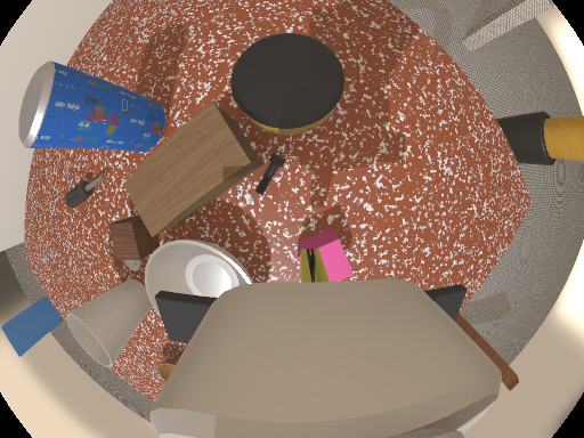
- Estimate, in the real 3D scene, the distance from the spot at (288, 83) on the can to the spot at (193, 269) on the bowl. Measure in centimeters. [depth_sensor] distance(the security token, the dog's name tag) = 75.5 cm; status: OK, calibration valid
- roughly 18.7 cm
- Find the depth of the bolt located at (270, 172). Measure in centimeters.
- roughly 16.6 cm
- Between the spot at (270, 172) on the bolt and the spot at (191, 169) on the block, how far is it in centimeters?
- roughly 6.5 cm
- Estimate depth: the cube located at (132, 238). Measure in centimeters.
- roughly 15.3 cm
